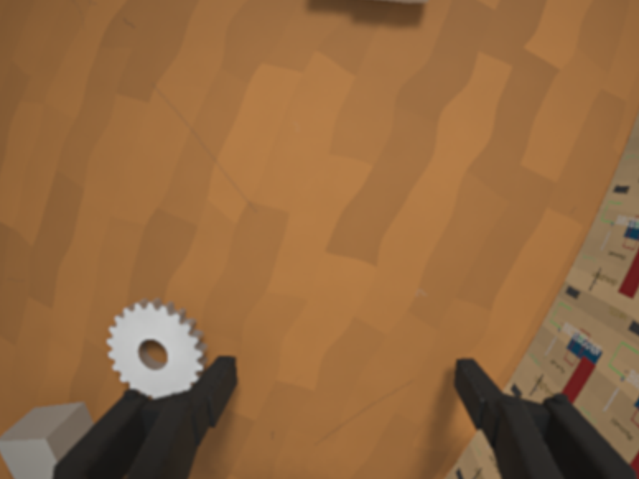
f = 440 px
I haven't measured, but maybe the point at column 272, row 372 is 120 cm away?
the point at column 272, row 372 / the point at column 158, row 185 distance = 7.8 cm
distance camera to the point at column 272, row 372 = 15.3 cm
